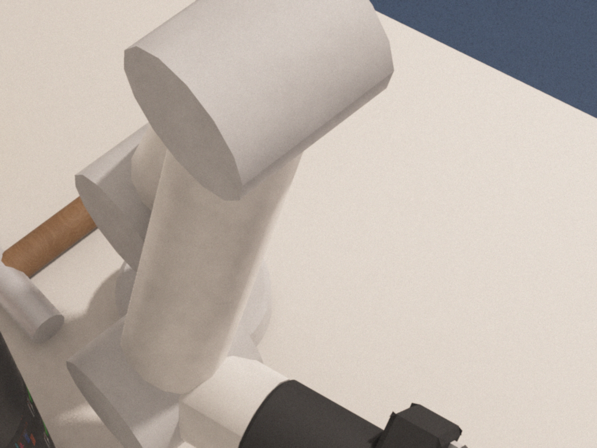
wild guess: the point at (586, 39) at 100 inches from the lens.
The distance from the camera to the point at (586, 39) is 82.1 inches.
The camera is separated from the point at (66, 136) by 41.4 inches.
